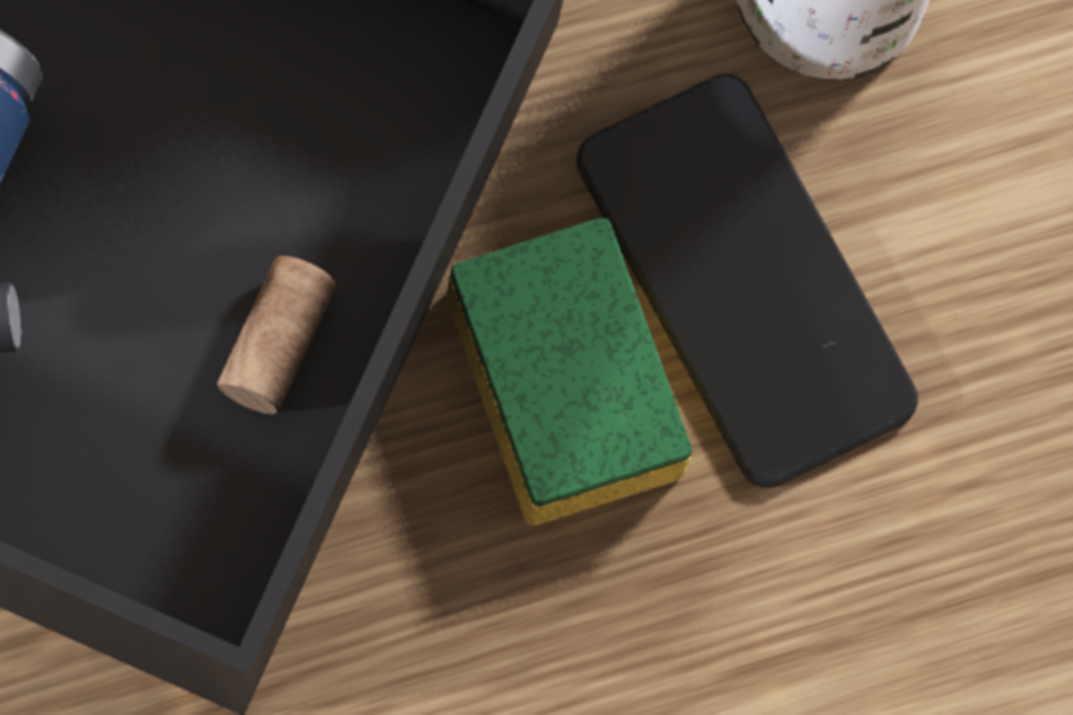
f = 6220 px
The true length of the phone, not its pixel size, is 0.15m.
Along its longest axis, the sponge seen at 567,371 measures 0.1m.
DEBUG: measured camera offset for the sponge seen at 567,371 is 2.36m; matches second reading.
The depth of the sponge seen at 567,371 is 2.36m.
